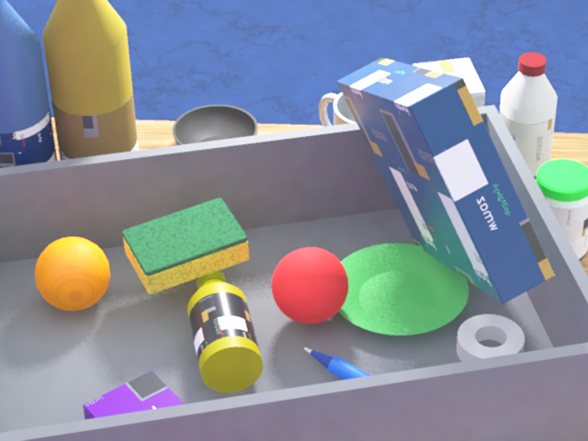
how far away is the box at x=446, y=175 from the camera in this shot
4.4 ft
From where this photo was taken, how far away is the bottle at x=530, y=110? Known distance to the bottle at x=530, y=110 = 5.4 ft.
5.4 ft
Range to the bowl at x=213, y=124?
5.9 ft
